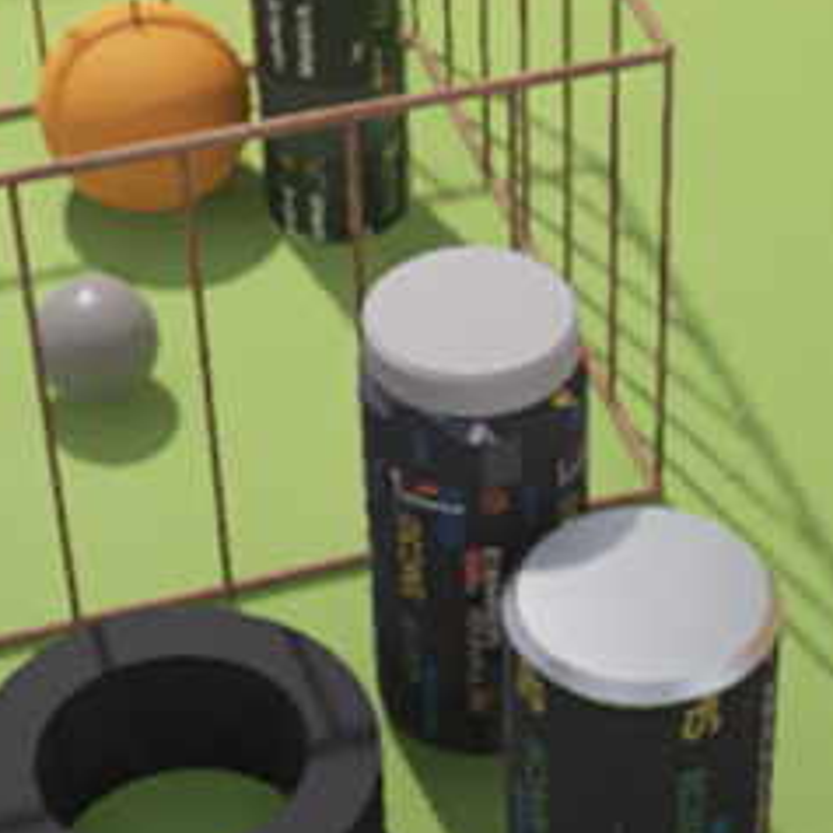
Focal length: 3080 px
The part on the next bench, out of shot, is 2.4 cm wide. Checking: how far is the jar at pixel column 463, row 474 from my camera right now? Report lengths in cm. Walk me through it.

Real size ≈ 6.1 cm
Edge pixels: (365, 502), (586, 502)
Size in pixels = 586 − 365 = 221 px
Distance from the camera = focal length × real size / size in pixels = 3080 × 6.1 / 221 = 85.0 cm
